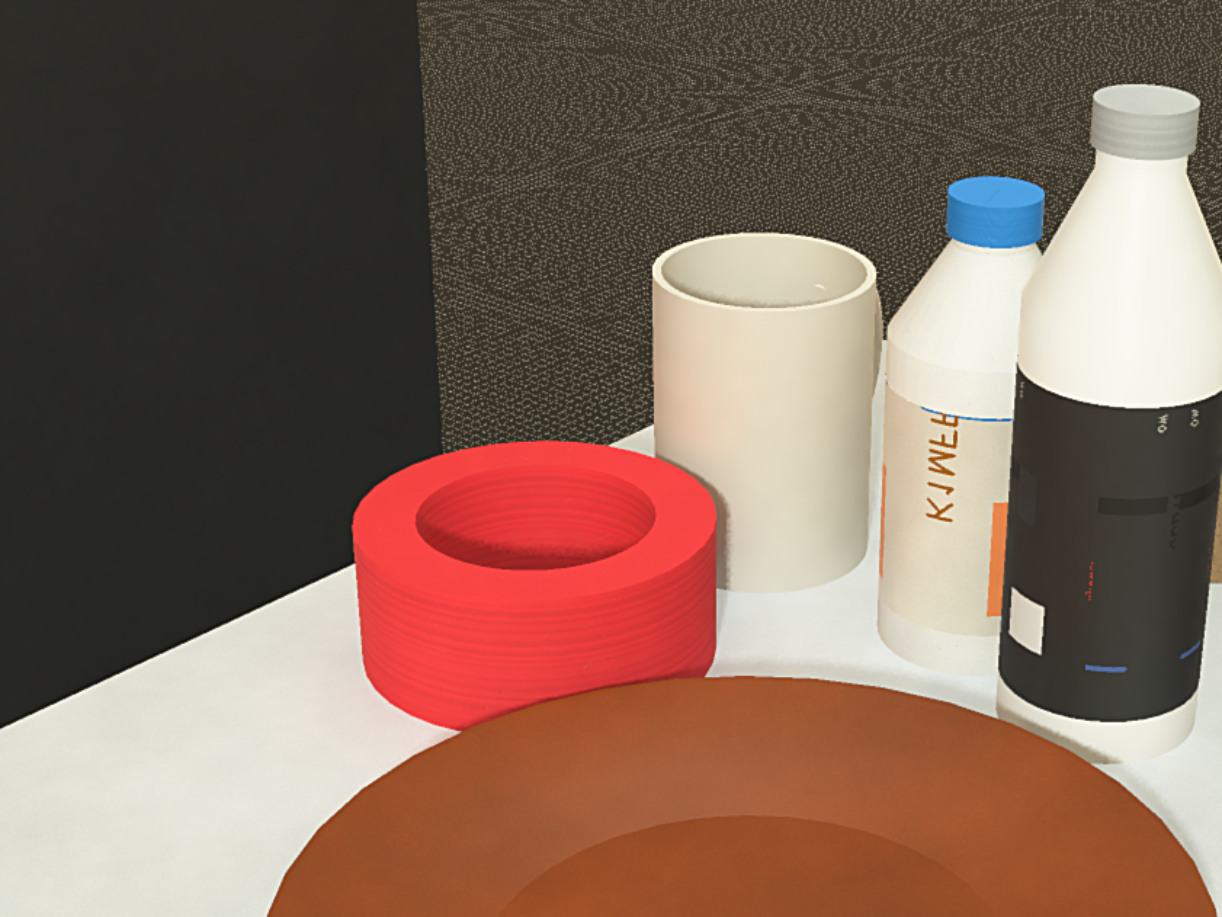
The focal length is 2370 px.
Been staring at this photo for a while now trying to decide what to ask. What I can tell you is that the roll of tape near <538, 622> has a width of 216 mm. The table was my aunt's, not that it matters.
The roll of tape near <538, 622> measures 216 mm across.
